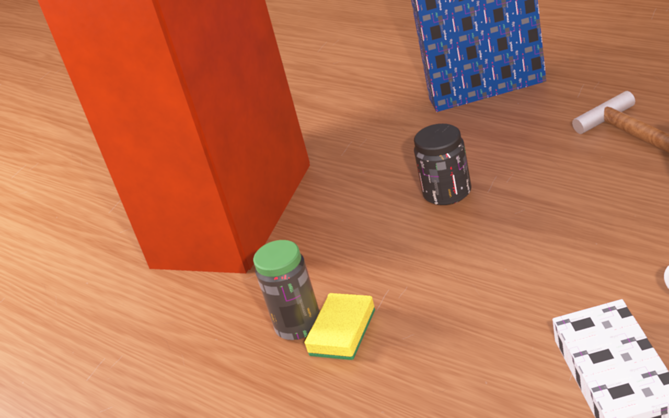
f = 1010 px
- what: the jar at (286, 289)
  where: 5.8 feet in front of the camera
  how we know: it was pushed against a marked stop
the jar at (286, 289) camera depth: 5.8 feet.
